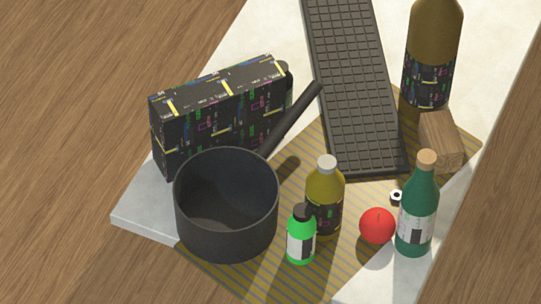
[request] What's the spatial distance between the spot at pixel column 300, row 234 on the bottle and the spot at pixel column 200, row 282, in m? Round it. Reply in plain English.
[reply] About 1 meter.
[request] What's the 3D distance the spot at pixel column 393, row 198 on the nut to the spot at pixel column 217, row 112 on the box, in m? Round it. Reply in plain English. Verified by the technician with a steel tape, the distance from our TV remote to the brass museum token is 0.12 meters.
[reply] The distance is about 0.3 meters.
